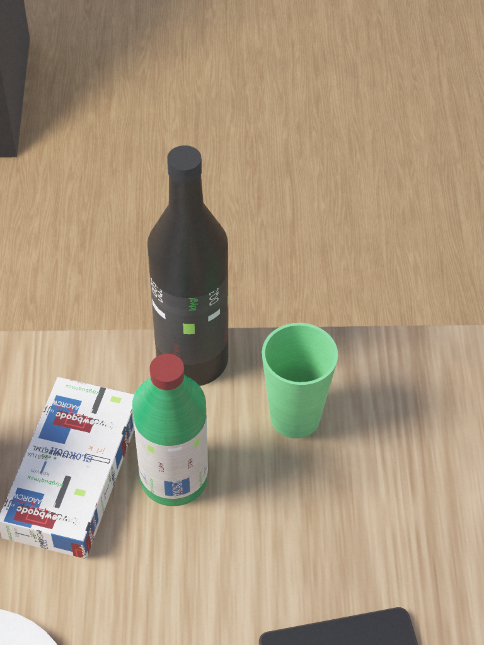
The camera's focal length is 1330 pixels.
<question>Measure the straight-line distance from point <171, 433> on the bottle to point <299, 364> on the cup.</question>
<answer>approx. 0.193 m</answer>
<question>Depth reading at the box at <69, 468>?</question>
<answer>approx. 1.278 m</answer>
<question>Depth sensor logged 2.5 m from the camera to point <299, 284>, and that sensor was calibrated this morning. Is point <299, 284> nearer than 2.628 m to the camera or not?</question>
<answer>yes</answer>
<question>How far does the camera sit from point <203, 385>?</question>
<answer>approx. 1.498 m</answer>
